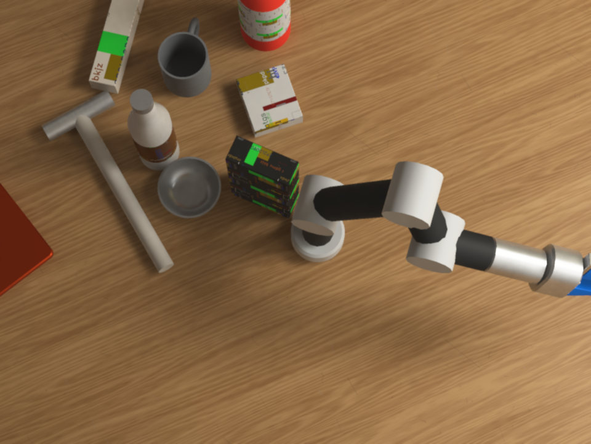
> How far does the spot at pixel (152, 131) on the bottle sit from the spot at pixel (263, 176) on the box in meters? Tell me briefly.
My estimate is 0.17 m.
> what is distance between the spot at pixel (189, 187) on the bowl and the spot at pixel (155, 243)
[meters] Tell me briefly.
The distance is about 0.1 m.
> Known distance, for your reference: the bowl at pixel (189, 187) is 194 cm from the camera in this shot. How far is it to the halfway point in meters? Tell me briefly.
That comes to 0.97 m.
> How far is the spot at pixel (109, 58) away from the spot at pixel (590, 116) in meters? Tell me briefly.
I get 0.72 m.
